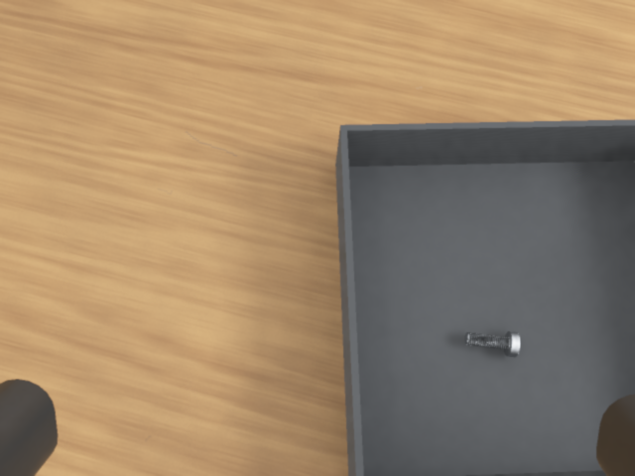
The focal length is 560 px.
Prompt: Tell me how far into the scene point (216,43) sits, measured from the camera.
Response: 30.6 cm

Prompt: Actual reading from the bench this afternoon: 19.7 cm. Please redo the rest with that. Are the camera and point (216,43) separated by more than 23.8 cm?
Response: no

